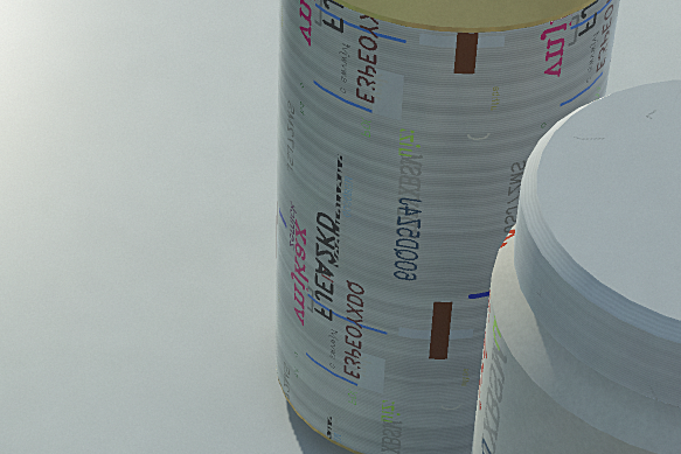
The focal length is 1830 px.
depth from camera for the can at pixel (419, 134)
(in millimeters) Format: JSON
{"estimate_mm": 340}
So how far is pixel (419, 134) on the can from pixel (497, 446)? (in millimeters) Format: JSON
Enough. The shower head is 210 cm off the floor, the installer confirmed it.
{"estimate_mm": 84}
